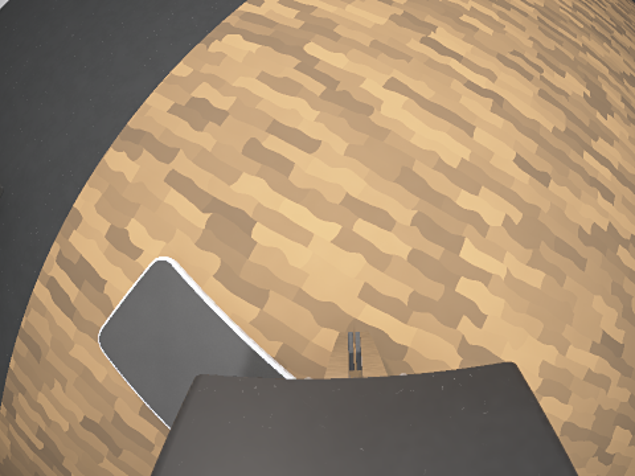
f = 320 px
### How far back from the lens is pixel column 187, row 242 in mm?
176

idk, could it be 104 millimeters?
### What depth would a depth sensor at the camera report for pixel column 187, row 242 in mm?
176

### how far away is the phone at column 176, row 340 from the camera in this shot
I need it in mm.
157

